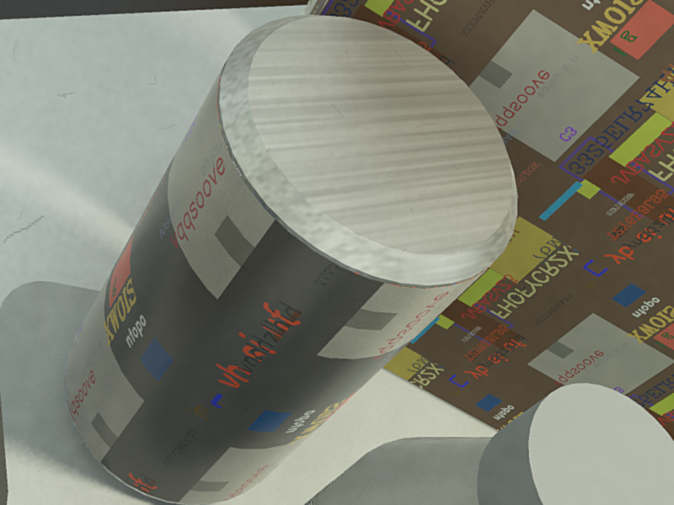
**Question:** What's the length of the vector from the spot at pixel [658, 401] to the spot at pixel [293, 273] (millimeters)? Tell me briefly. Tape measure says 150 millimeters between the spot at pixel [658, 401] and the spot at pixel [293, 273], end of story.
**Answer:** From what you told me, 150 millimeters.

